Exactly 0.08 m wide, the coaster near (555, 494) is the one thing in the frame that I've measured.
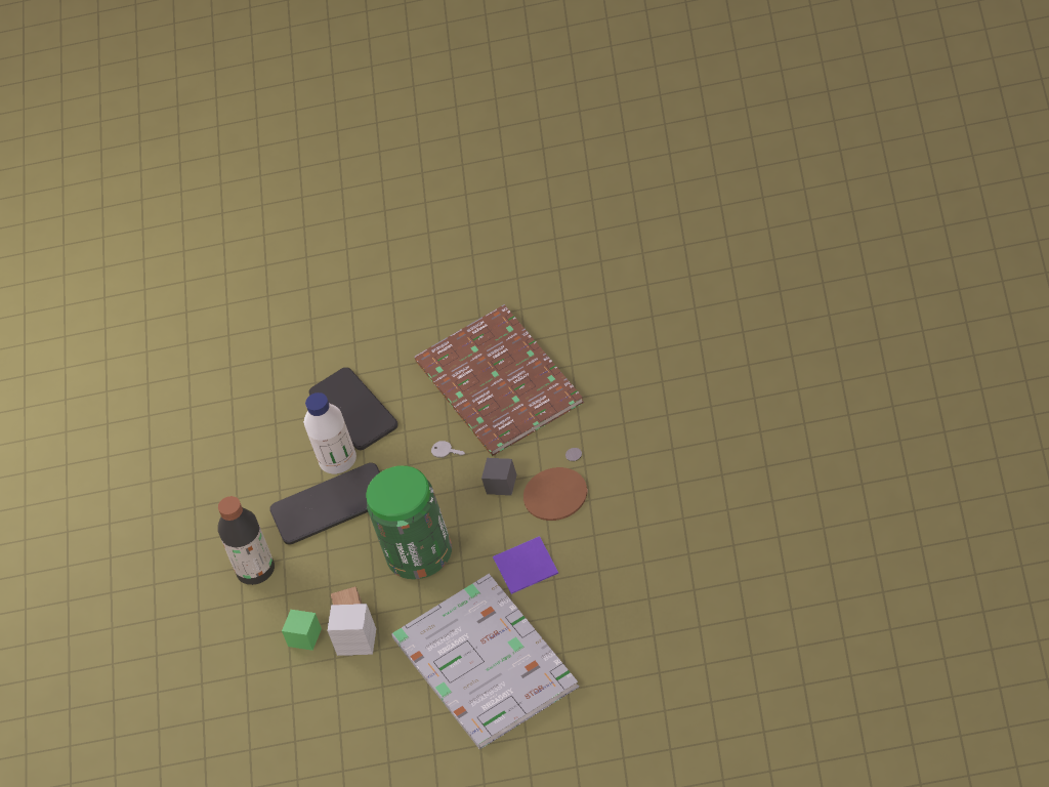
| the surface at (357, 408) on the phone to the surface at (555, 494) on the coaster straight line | 0.32 m. |
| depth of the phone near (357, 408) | 4.79 m. |
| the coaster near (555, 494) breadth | 0.08 m. |
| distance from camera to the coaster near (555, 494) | 4.64 m. |
